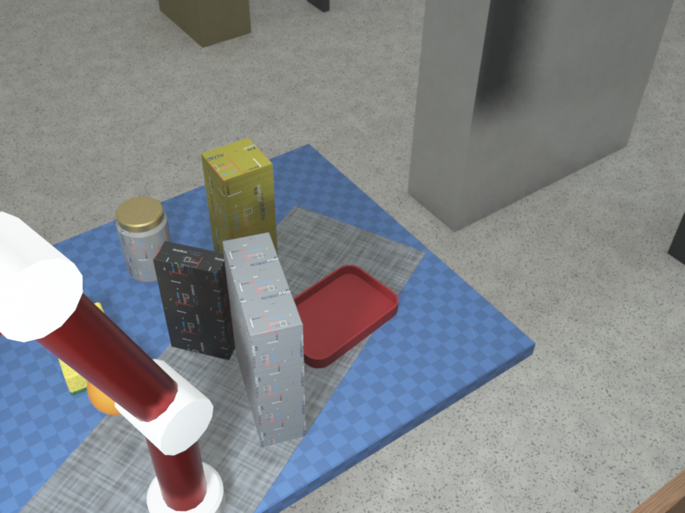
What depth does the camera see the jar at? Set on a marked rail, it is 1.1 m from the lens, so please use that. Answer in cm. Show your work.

Distance from the camera = 110.0 cm (given)
So the depth is 110.0 cm.
